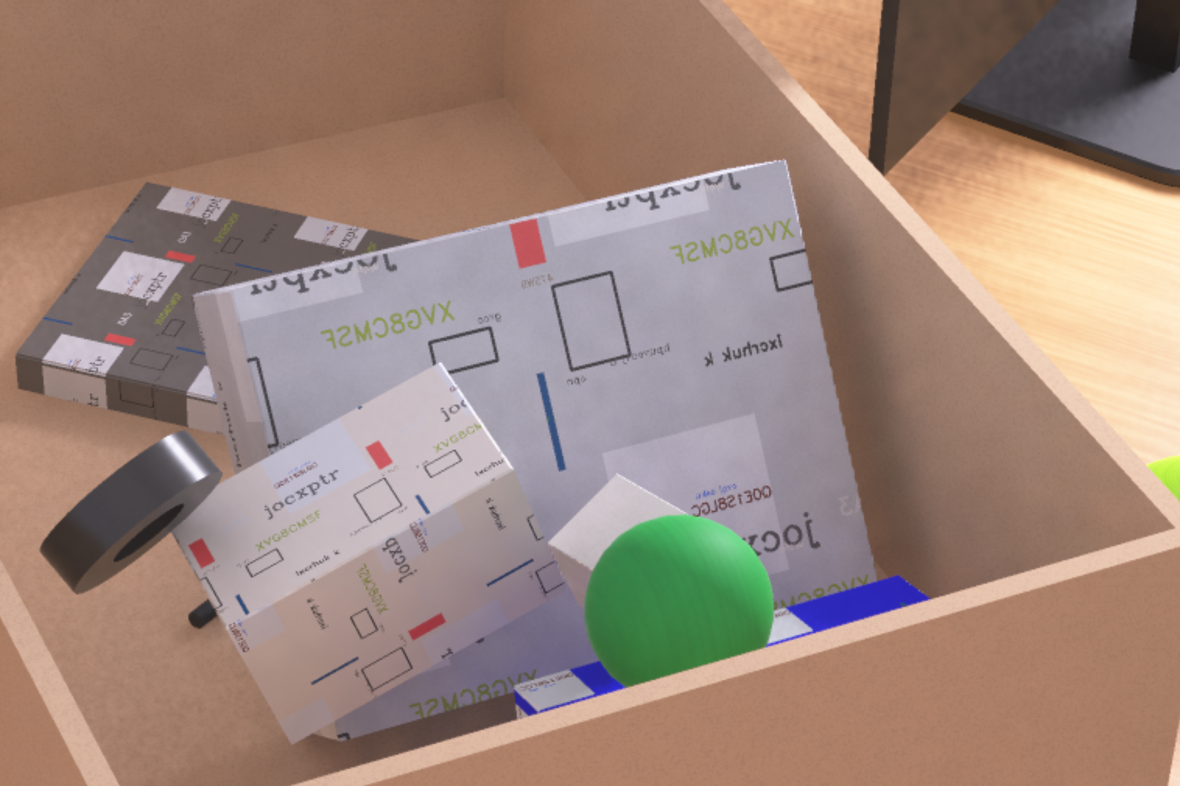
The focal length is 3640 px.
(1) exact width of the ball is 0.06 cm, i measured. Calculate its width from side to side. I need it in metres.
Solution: 0.06 cm can't be right. It looks like about 0.06 meters.
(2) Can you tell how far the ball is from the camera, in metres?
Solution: 1.25 meters
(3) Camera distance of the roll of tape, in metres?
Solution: 1.25 meters
